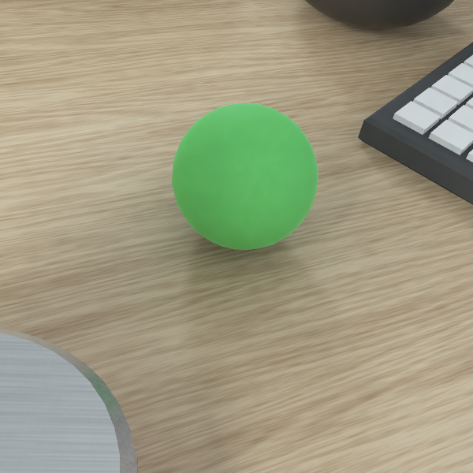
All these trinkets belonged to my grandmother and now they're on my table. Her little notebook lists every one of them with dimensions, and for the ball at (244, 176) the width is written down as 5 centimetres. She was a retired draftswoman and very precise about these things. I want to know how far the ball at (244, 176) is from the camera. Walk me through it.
Actual size ≈ 5.0 cm, as given
Endpoints: (172, 176), (317, 176)
Size in pixels = 317 − 172 = 145 px
Focal length ≈ 630 px
Depth = focal length × actual size ÷ size in pixels = 630 × 5.0 ÷ 145 = 21.7 cm
